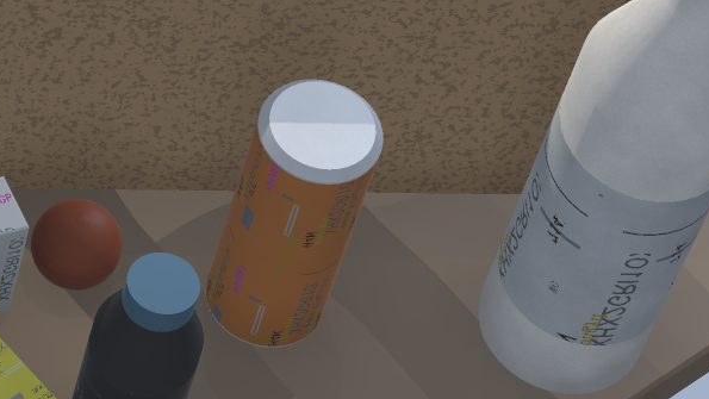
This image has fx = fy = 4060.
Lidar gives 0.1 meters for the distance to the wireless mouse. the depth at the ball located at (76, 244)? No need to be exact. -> 1.7 meters
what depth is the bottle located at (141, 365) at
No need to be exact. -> 1.6 meters
